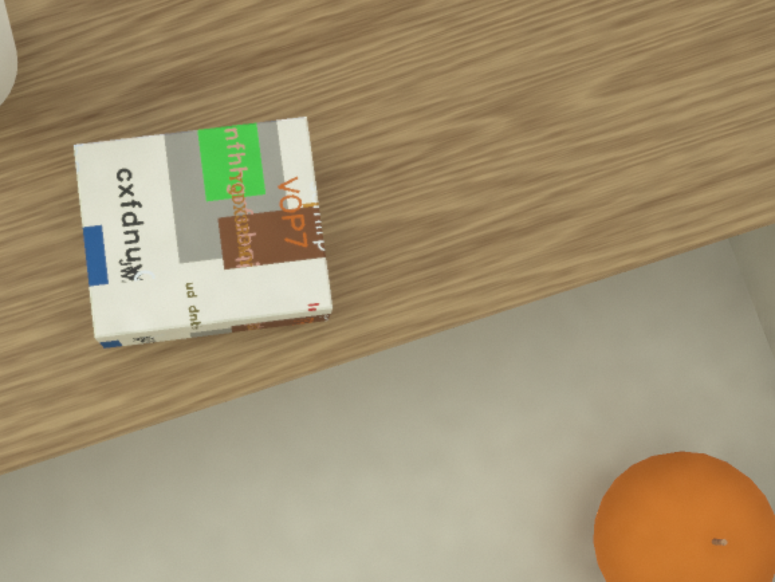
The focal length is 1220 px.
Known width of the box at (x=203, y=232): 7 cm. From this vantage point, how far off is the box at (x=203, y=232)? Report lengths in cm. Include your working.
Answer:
Physical size = 7.0 cm (as stated)
Opposite edges: (84, 247), (320, 217)
Size in the image = √((320 − 84)² + (247 − 217)²) = 238 px
Depth = focal length × physical size / size in the image = 1220 × 7.0 / 238 = 35.9 cm
